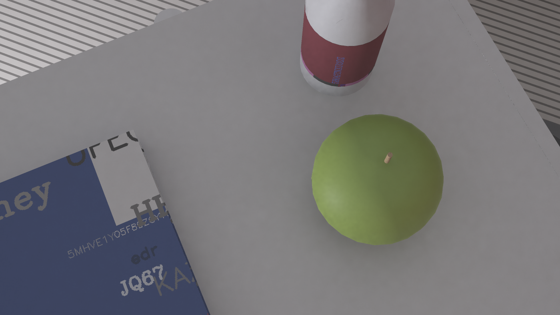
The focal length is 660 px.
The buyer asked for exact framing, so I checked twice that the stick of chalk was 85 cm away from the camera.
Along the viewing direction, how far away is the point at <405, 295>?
37.8 cm
